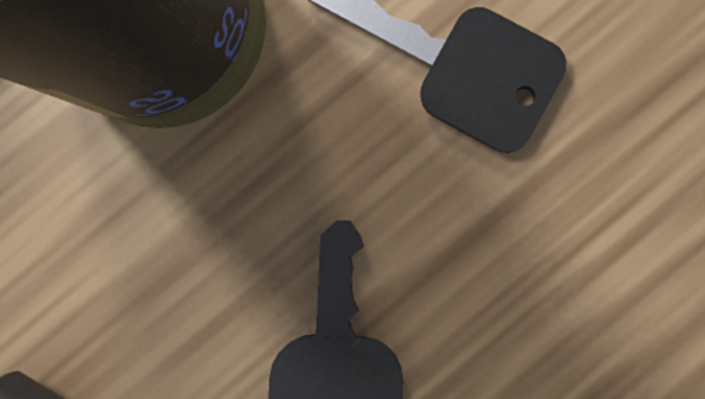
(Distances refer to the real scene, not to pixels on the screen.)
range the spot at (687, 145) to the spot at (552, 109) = 0.028 meters
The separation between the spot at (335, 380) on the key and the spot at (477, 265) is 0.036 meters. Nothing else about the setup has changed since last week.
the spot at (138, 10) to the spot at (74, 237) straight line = 0.076 meters
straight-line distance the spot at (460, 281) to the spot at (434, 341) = 0.013 meters
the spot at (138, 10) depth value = 0.112 meters
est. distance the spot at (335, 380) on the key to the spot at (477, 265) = 0.036 meters
